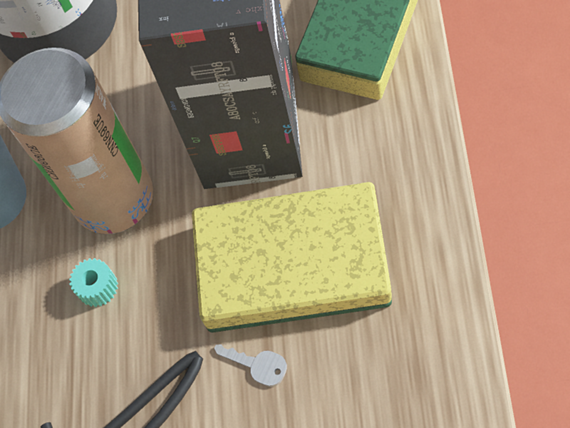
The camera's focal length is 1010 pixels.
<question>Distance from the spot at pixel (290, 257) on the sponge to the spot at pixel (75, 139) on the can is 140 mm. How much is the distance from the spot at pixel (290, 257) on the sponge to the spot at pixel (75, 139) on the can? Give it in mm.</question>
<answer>140 mm</answer>
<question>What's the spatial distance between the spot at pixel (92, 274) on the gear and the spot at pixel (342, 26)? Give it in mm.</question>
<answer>approximately 218 mm</answer>
